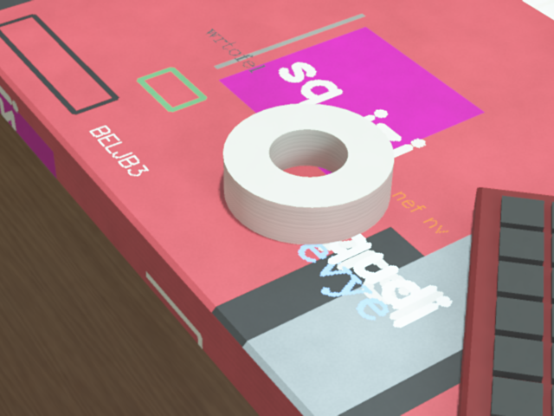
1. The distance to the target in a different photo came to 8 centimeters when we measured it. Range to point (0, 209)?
approximately 187.8 centimeters
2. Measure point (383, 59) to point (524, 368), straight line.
approximately 21.5 centimeters
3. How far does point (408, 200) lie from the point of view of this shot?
approximately 48.6 centimeters
